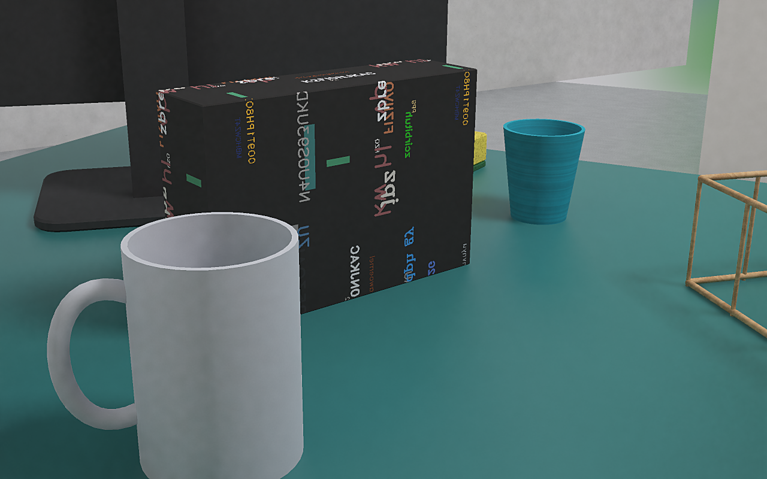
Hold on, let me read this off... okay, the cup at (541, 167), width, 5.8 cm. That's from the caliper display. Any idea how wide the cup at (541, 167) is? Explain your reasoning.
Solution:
Actual span ≈ 5.8 cm (given)
So the width is 5.8 cm.
